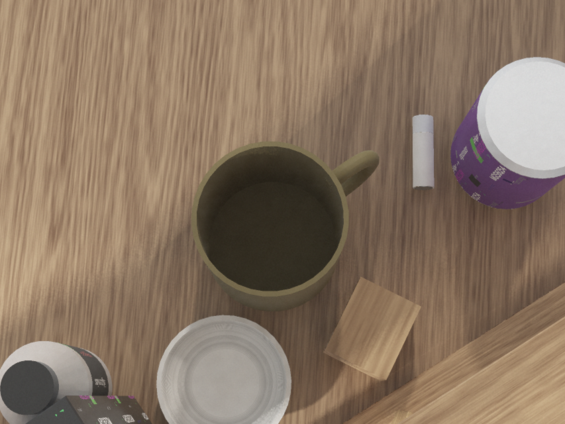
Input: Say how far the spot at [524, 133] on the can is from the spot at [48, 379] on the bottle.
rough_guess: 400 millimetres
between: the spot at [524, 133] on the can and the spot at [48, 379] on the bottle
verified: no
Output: 307 millimetres
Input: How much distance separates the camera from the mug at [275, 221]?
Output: 706 millimetres
